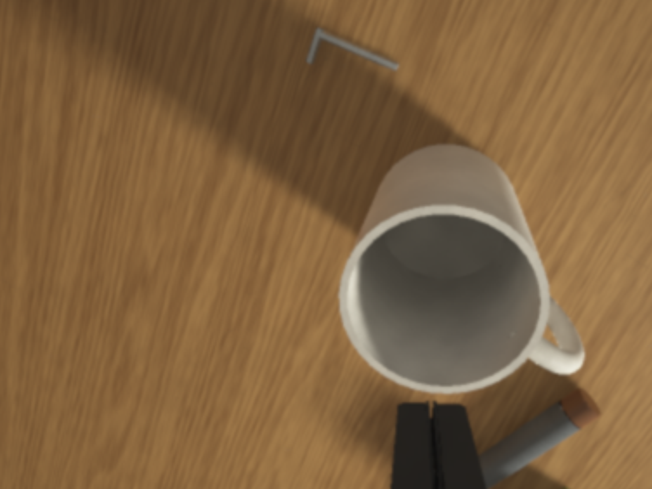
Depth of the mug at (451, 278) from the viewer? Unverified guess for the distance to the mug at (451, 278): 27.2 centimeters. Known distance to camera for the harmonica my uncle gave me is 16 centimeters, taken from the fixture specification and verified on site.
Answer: around 30.1 centimeters
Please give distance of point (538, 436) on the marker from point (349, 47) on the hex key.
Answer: around 22.8 centimeters
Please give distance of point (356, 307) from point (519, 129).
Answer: around 12.5 centimeters
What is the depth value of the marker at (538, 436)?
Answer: around 31 centimeters
